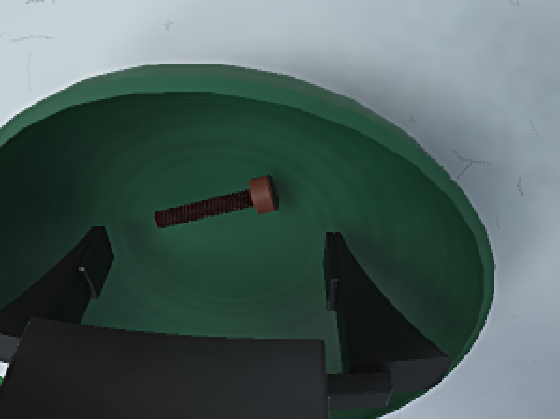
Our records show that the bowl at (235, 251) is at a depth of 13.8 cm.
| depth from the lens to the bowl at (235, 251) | 13.8 cm |
